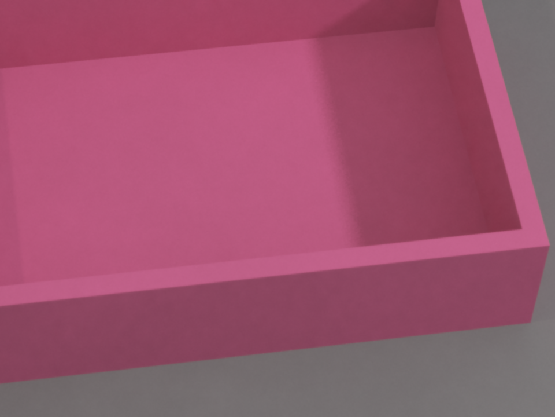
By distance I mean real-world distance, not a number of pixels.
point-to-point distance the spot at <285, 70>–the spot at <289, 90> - 0.007 m.
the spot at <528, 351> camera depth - 0.536 m.
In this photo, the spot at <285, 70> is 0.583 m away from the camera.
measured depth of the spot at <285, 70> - 0.583 m.
